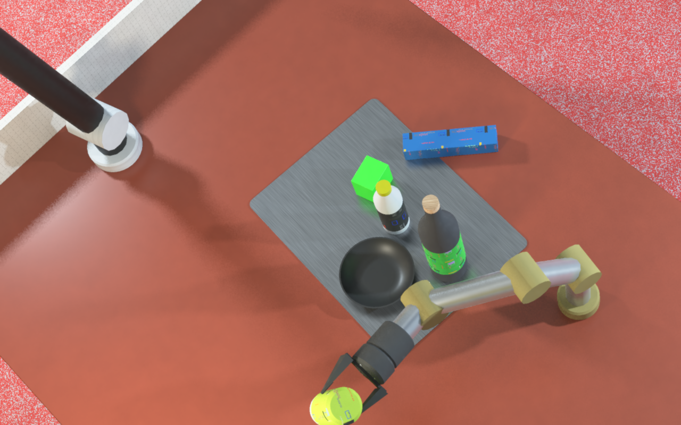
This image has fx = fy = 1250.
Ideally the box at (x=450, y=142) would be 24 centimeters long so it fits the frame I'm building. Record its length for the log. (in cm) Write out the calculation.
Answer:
Distance from the camera: about 257.8 cm
Edge pixels: (402, 146), (497, 138)
Size in pixels = sqrt((497 - 402)^2 + (146 - 138)^2) = 95 px
Physical size = distance from the camera * size in pixels / focal length = 257.8 * 95 / 1250 = 19.6 cm
